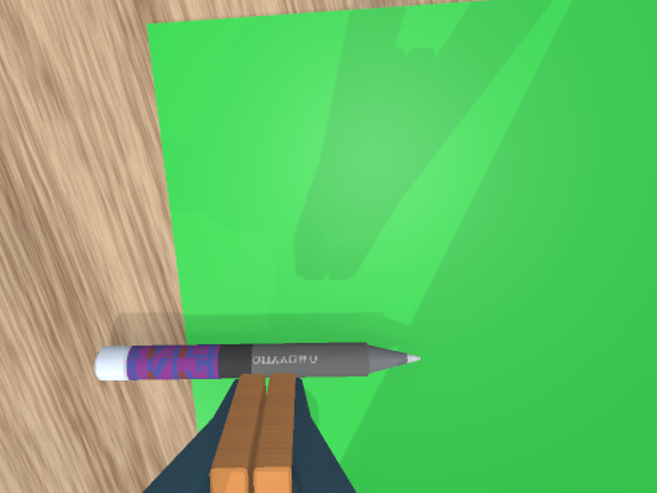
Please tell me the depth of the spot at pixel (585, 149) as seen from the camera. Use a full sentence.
The camera is separated from the spot at pixel (585, 149) by 137 mm.

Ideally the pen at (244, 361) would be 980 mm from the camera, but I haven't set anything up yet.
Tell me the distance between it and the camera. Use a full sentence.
The pen at (244, 361) sits 136 mm from the camera.

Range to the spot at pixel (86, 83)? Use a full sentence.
Seen from the camera, the spot at pixel (86, 83) lies at a depth of 128 mm.

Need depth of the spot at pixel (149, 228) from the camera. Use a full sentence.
The distance between the lens and the spot at pixel (149, 228) is 137 mm.

